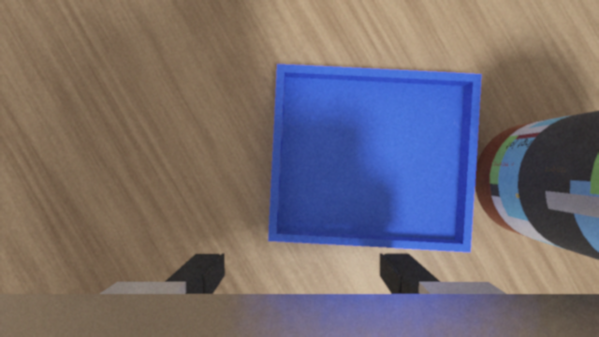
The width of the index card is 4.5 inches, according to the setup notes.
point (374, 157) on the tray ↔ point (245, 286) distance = 4.3 inches
